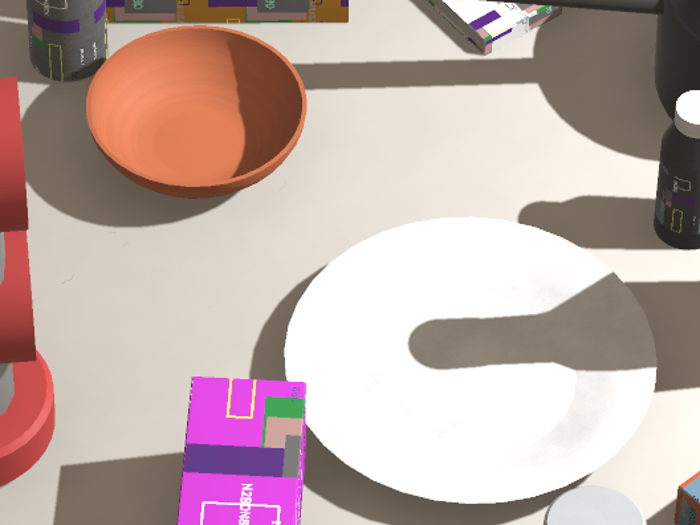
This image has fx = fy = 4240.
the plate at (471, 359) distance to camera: 2.69 metres
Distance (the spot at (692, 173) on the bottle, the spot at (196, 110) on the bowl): 0.35 metres
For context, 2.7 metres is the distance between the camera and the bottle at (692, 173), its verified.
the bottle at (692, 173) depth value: 2.7 metres
